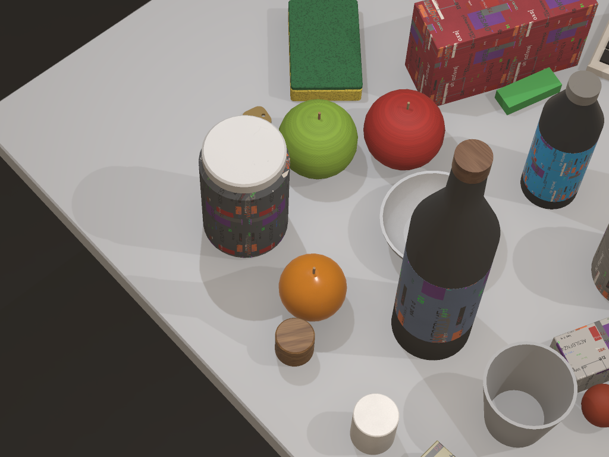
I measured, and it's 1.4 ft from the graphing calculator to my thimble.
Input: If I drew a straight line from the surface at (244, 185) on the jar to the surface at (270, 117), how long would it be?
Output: 0.7 ft
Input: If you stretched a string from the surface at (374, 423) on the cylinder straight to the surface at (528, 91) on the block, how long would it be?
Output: 1.4 ft
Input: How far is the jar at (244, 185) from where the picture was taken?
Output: 4 ft
